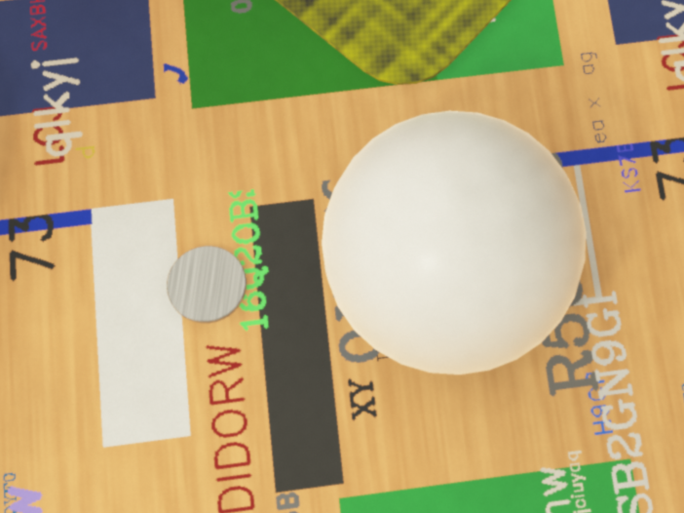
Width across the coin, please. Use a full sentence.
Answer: For the coin, the width is 1.9cm.
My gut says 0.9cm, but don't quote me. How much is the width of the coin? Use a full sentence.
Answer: The true width of the coin is 1.9cm.
